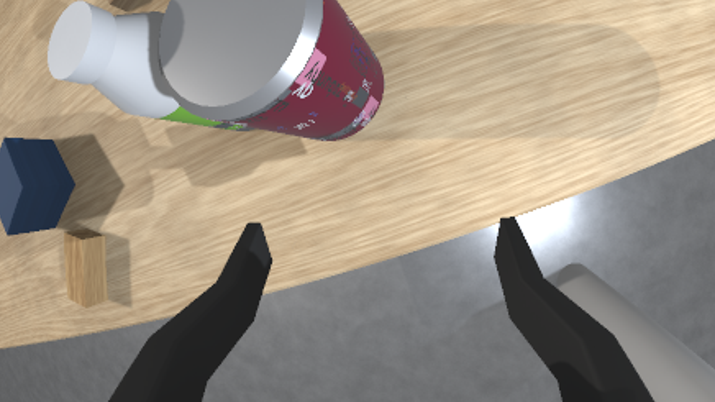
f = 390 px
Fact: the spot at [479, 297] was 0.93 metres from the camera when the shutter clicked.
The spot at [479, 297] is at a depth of 0.93 metres.
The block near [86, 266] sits 0.272 metres from the camera.
